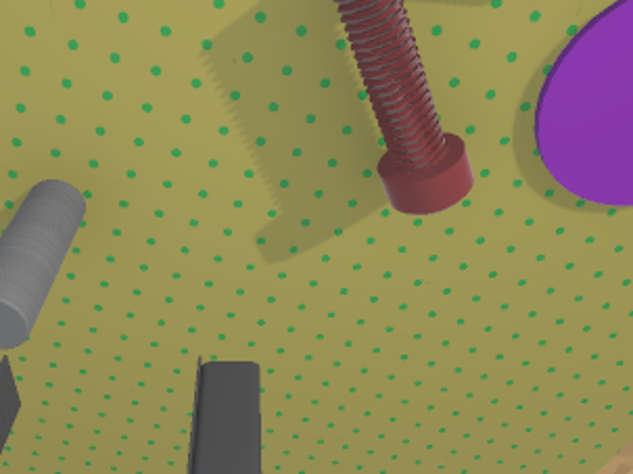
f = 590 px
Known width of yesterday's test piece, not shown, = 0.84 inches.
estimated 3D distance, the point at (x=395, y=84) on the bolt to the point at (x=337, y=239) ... 3.1 inches.
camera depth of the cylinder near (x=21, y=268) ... 7 inches.
